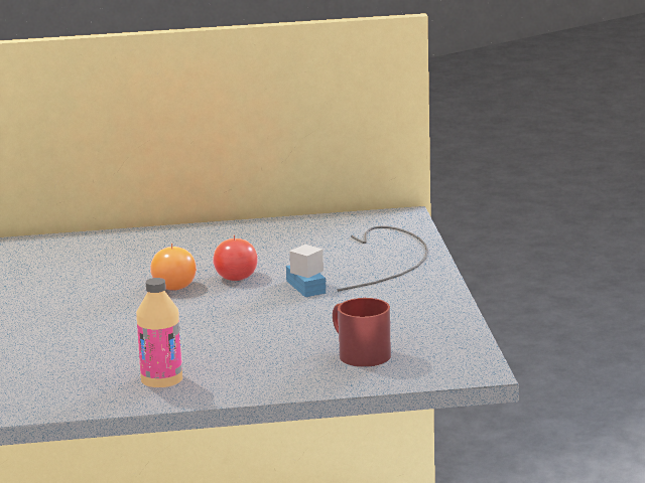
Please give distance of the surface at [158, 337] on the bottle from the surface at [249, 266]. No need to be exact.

Approx. 0.4 m.

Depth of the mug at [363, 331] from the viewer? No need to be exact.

Approx. 3.2 m.

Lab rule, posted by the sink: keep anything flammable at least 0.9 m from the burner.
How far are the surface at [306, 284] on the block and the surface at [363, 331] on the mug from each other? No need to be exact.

Approx. 0.3 m.

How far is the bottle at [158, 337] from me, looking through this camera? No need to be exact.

Approx. 3.1 m.

